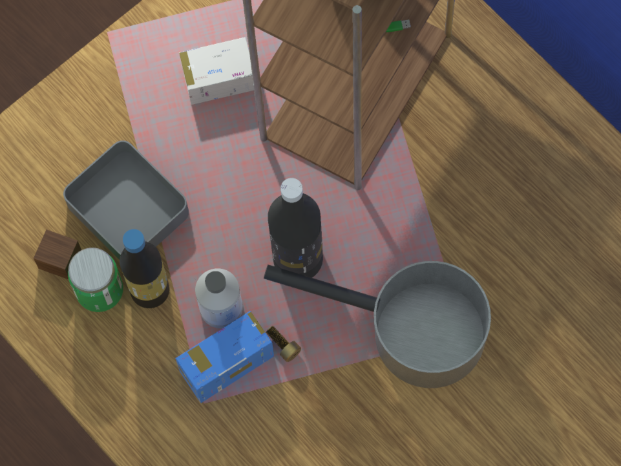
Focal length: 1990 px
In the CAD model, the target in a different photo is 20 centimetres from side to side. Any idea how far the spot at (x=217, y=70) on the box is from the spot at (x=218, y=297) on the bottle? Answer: about 39 centimetres
